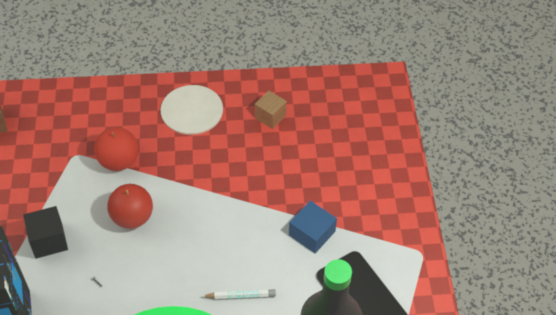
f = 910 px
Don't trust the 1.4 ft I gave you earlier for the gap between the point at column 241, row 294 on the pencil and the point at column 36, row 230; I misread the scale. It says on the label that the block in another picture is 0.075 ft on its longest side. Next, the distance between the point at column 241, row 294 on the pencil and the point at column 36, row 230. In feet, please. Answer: 1
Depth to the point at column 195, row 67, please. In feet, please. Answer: 9.2
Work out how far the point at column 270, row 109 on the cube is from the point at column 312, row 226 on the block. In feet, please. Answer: 0.8
